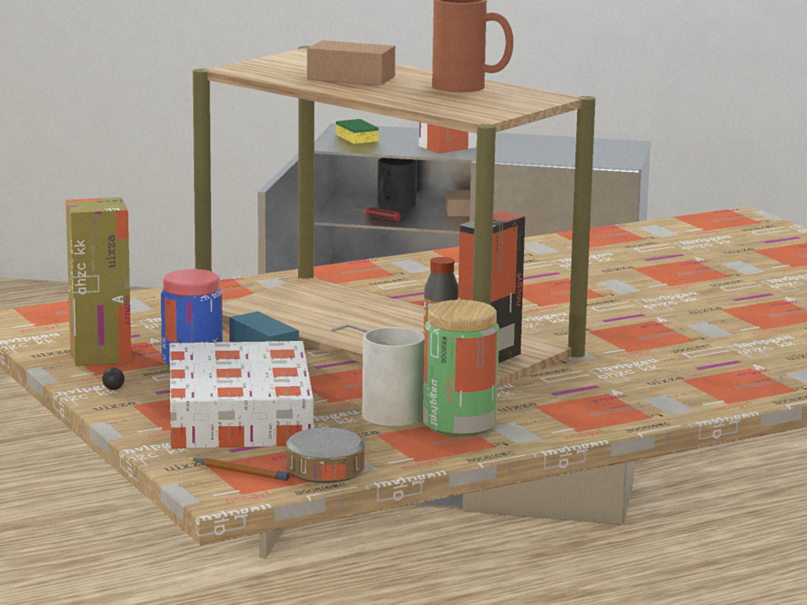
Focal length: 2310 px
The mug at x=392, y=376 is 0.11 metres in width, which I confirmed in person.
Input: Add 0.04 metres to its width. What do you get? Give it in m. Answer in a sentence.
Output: That comes to 0.15 metres.
